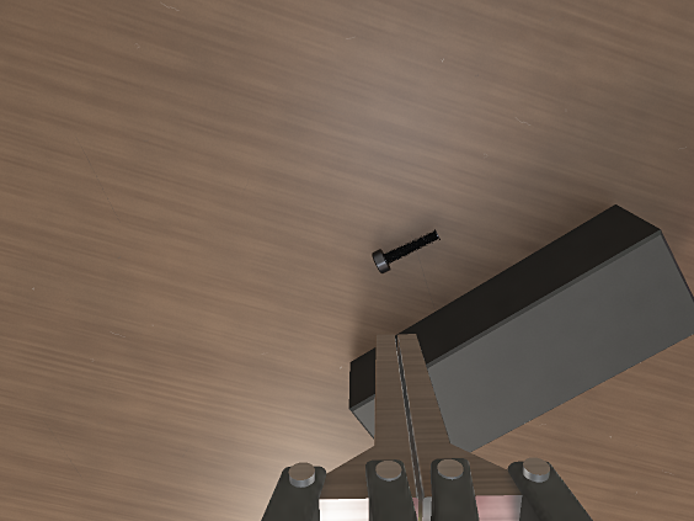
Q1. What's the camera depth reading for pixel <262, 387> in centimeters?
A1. 29.6 cm

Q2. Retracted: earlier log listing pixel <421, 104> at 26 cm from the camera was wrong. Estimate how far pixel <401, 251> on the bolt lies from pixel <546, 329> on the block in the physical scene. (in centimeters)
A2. 7.4 cm

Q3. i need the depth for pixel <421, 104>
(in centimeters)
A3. 24.5 cm

